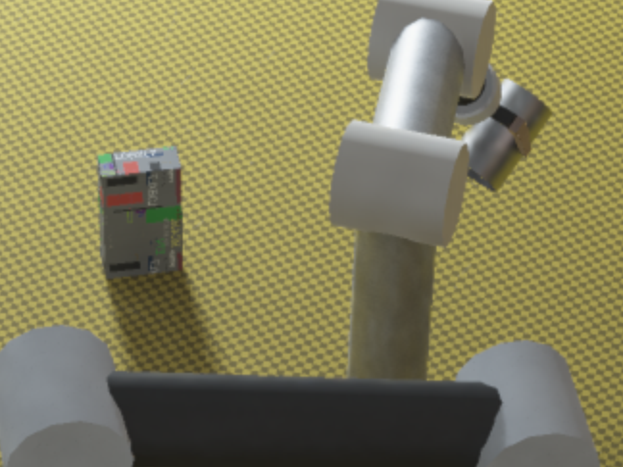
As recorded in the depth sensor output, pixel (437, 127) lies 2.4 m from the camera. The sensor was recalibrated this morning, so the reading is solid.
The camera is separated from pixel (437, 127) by 2.4 m.
